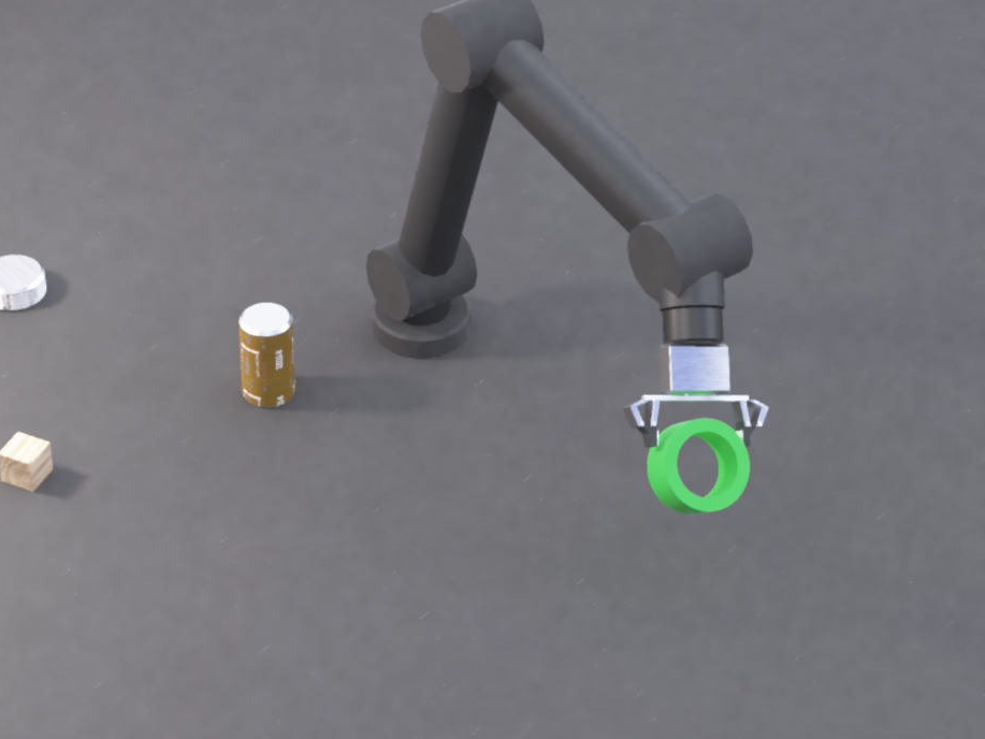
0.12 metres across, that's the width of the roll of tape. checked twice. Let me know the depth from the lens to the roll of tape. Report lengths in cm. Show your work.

True span: about 12.0 cm, as given
Opposite edges: (648, 473), (748, 459)
Apparent span = sqrt((748 - 648)^2 + (473 - 459)^2) = 101 px
Focal length: about 2700 px
Depth = focal length * true span / apparent span = 2700 * 12.0 / 101 = 320.8 cm
